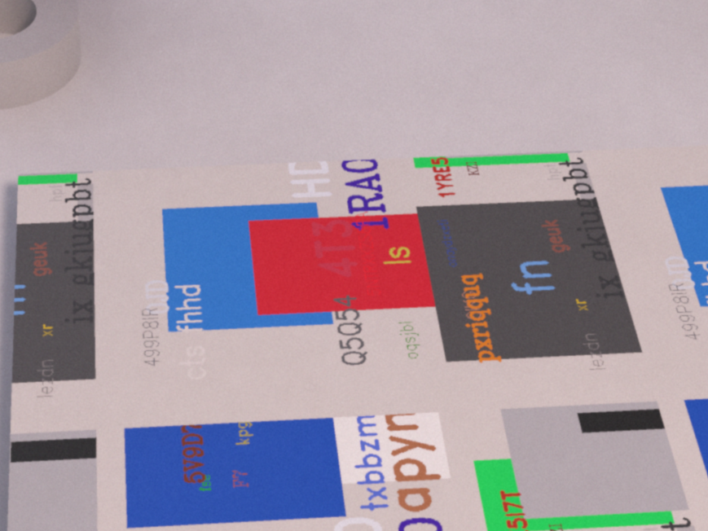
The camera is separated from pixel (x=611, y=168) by 68.3 cm.
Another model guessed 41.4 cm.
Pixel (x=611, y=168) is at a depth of 68.3 cm.
